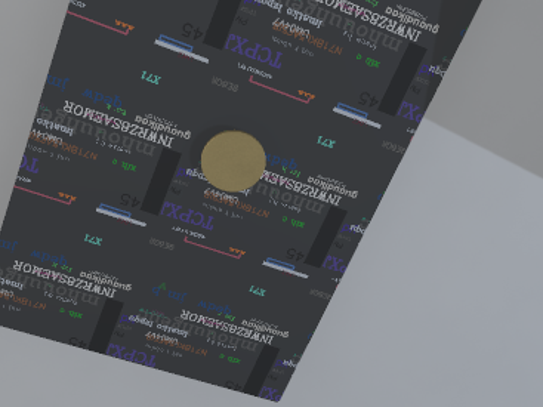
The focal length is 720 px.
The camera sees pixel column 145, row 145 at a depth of 24.8 cm.
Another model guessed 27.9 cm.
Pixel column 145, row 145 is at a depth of 24.8 cm.
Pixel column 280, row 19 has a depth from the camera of 23.4 cm.
